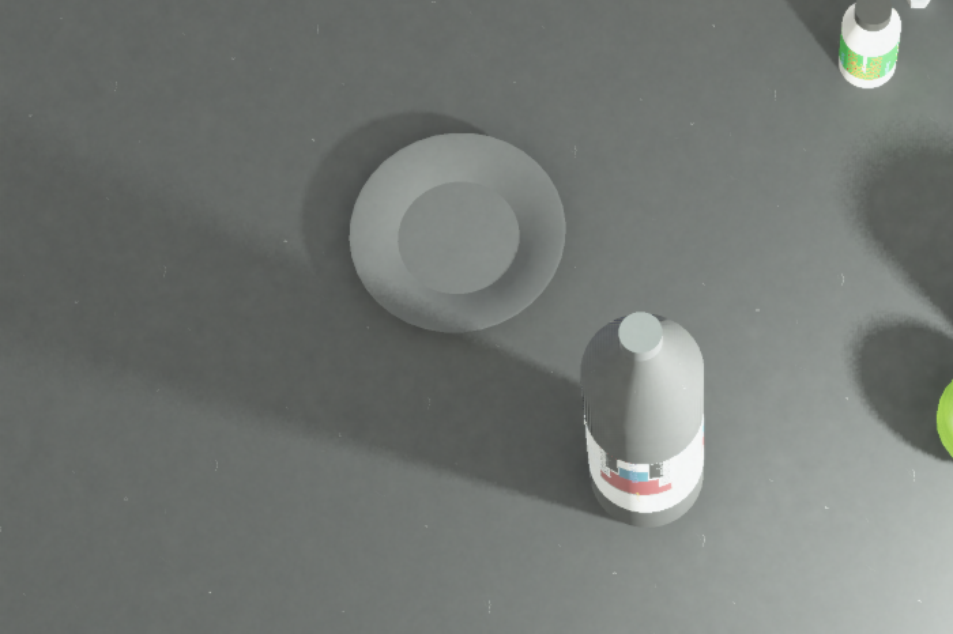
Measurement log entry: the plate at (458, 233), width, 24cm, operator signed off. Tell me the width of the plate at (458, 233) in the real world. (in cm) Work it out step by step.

Actual span = 24.0 cm (your figure)
So the width is 24.0 cm.
